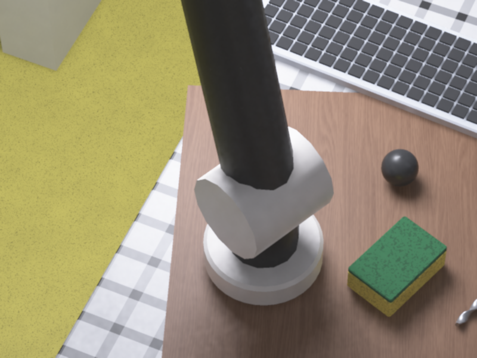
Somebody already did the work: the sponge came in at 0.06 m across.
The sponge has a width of 0.06 m.
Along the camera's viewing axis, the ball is 1.89 m out.
